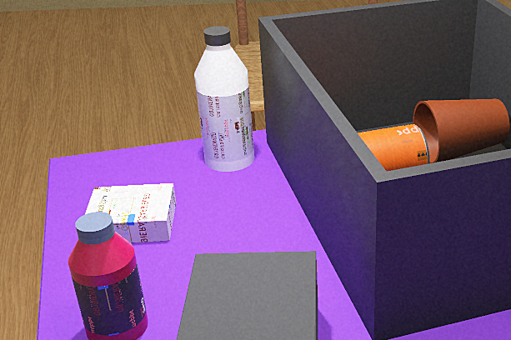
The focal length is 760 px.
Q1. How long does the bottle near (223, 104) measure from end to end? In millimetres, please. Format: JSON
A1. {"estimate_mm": 176}

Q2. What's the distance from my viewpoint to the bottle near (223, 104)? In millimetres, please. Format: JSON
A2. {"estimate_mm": 892}

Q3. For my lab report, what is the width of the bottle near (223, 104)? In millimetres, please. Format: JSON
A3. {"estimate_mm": 60}

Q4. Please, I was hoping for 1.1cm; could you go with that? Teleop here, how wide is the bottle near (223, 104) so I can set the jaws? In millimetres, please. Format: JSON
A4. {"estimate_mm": 60}

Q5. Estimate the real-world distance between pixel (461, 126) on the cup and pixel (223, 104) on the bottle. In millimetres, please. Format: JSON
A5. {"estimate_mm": 282}

